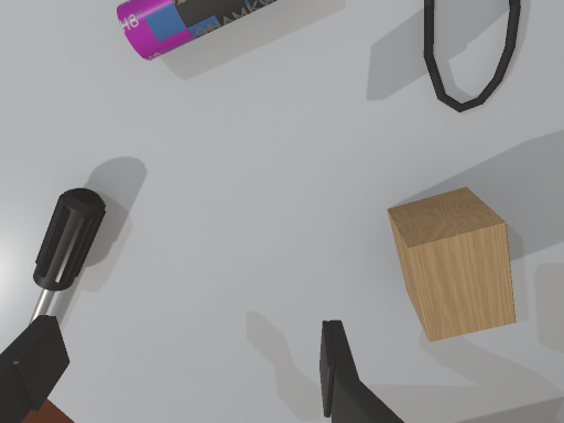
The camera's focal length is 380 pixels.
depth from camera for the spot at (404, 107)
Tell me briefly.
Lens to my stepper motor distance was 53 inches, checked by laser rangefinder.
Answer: Relative to the camera, the spot at (404, 107) sits at a depth of 6.6 inches.
